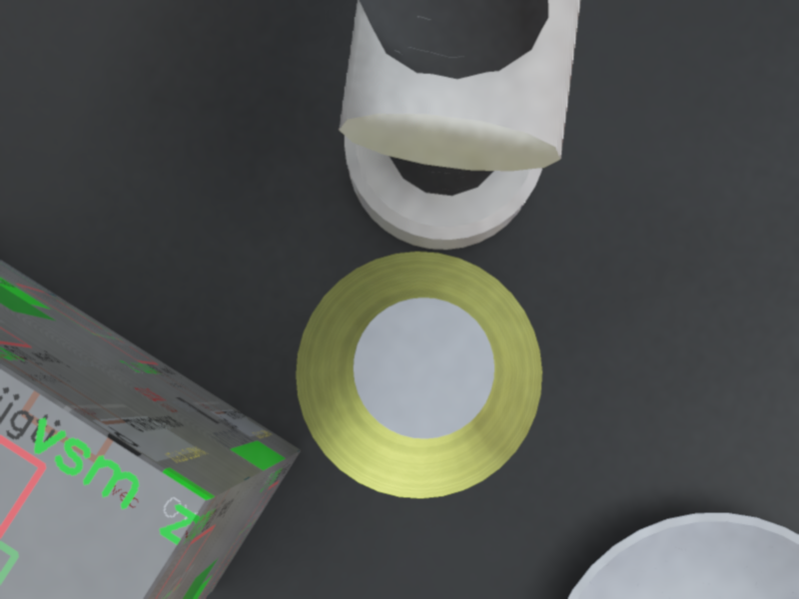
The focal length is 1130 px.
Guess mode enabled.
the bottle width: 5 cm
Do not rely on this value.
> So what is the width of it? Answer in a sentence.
The bottle measures 6.4 cm across.
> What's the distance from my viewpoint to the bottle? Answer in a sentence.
The distance from the camera to the bottle is 23.9 cm.
